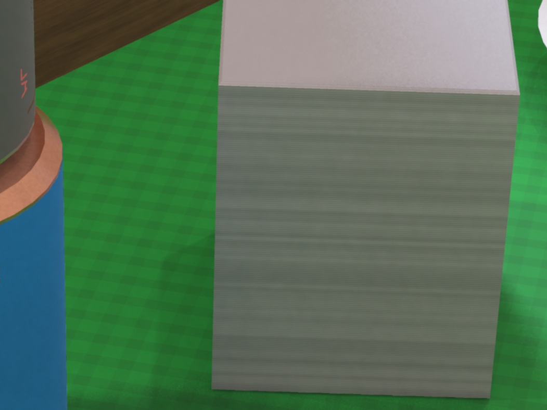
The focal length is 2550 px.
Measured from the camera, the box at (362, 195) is 0.66 metres away.
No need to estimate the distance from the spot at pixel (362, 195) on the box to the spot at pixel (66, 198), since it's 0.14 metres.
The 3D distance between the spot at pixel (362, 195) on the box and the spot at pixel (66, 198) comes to 0.14 metres.
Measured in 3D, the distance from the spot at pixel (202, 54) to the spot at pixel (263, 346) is 0.181 metres.
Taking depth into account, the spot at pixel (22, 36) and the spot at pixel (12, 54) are 0.006 metres apart.
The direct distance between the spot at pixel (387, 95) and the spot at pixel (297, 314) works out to 0.071 metres.
